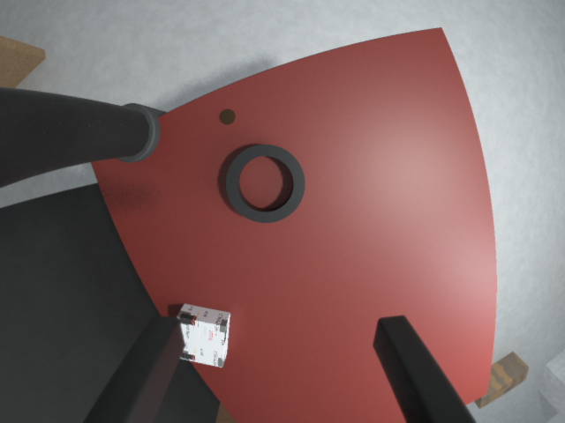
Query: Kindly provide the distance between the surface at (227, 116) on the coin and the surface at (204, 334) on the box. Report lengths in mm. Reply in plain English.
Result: ~334 millimetres
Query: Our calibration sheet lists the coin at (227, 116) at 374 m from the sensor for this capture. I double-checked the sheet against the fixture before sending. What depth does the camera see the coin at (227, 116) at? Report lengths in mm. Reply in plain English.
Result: It looks closer to 374 millimetres, so I'd double-check that 374 m.
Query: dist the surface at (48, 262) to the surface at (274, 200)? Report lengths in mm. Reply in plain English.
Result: 514 millimetres
